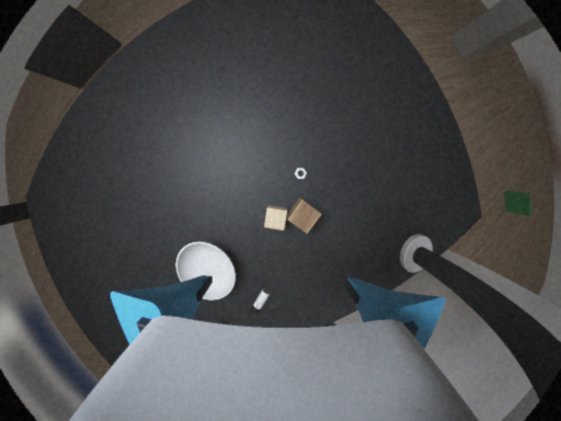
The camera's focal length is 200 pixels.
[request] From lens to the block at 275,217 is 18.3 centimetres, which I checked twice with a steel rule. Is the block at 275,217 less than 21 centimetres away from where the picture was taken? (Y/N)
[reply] Y.
